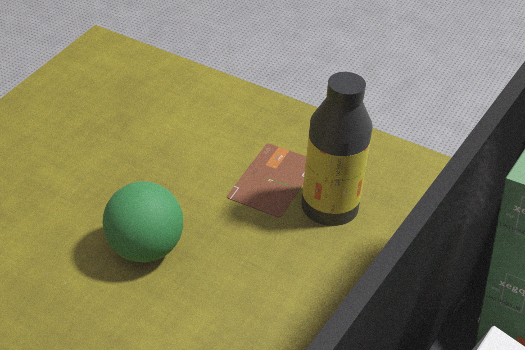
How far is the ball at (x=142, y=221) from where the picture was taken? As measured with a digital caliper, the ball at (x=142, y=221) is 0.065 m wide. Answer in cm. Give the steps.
Real span = 6.5 cm (your figure)
Endpoints: (102, 221), (183, 221)
Apparent span = 183 − 102 = 81 px
Focal length ≈ 910 px
Distance from the camera = focal length × real span / apparent span = 910 × 6.5 / 81 = 73.0 cm
